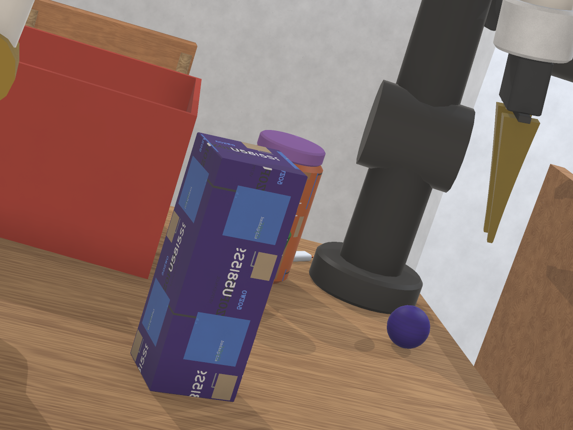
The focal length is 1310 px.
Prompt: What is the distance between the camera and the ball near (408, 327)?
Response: 1305 mm

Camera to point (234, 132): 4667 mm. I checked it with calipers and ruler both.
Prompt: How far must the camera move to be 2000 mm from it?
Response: 2667 mm

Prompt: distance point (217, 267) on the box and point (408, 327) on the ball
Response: 341 mm

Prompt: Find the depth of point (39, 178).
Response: 1254 mm

